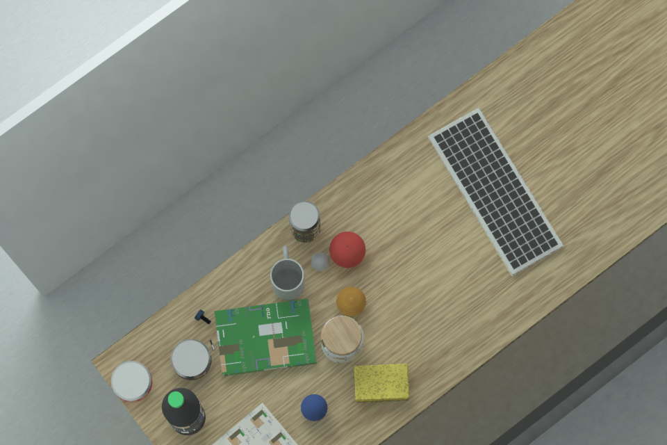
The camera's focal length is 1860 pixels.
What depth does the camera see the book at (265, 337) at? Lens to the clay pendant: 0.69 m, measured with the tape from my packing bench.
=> 3.95 m
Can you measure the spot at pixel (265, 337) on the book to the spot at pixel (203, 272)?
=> 0.8 m
